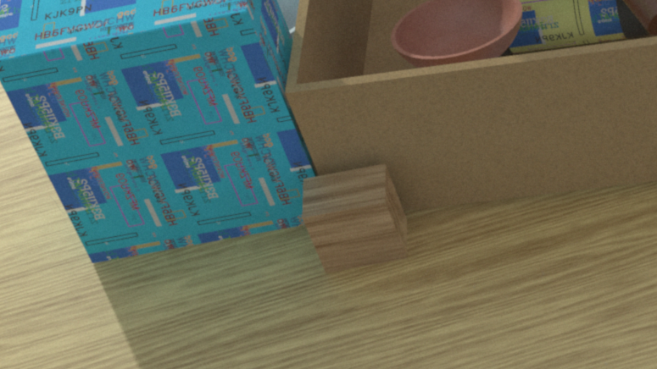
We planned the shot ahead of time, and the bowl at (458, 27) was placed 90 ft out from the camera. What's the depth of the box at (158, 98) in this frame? 6 ft
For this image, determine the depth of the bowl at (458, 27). 90 ft can't be right. It looks like about 6.3 ft.
